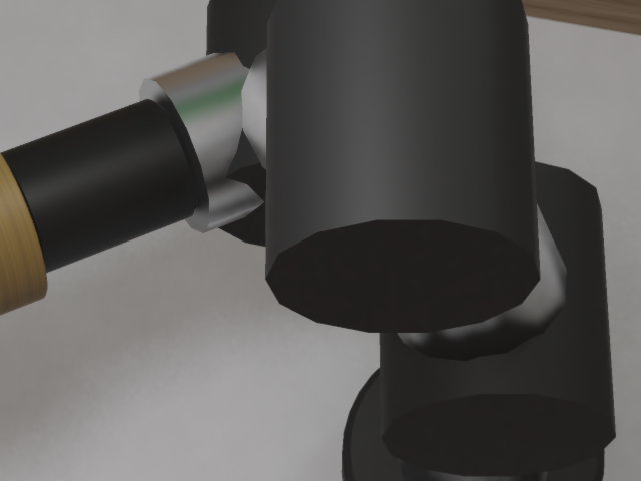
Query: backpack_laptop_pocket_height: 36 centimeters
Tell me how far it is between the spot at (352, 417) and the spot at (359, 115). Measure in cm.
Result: 35.8cm
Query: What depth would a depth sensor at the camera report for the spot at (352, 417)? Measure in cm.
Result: 114.6cm
